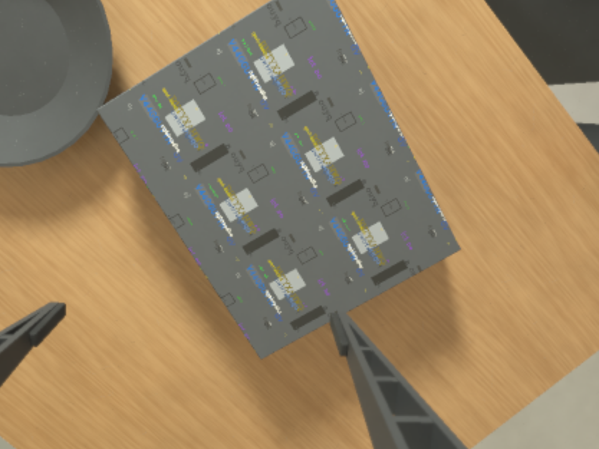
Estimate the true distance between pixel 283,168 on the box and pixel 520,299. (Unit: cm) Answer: 26.1 centimeters
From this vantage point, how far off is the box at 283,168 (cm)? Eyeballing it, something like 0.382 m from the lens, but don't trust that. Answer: 39.1 centimeters
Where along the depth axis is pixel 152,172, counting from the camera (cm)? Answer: 38.2 centimeters
